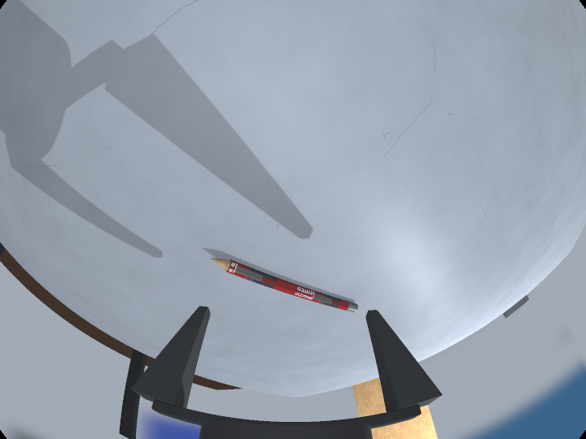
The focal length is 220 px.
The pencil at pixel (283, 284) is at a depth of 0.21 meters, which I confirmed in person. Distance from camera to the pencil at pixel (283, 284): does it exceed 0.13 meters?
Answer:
yes
